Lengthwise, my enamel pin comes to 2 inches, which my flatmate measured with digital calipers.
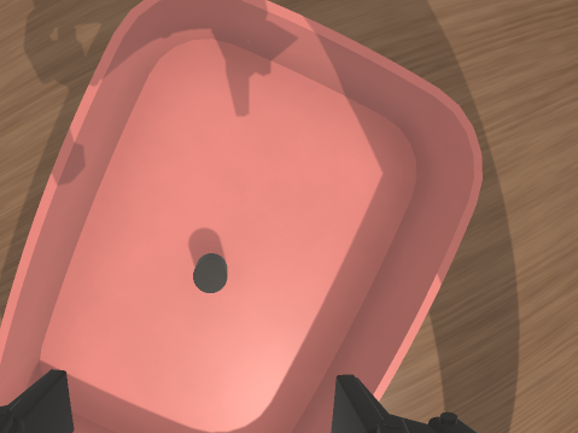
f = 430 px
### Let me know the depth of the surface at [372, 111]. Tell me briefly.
12 inches, roughly.

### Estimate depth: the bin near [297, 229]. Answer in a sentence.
I'd say 12 inches.

